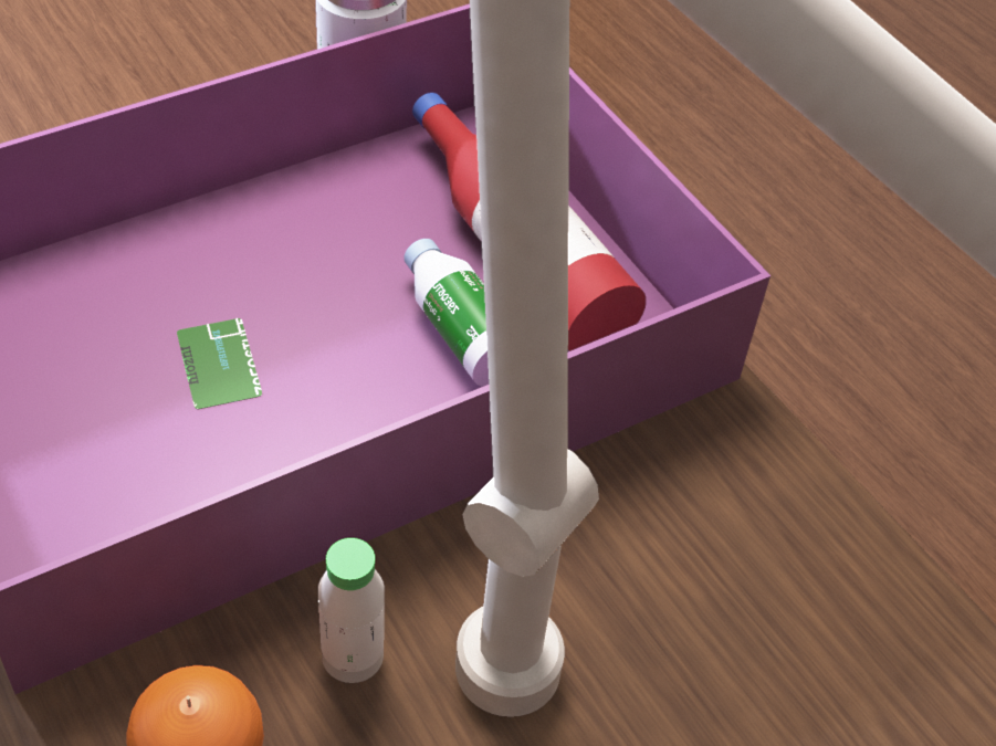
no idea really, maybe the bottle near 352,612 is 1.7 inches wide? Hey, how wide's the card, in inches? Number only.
2.1
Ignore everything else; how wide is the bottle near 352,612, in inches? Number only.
1.6
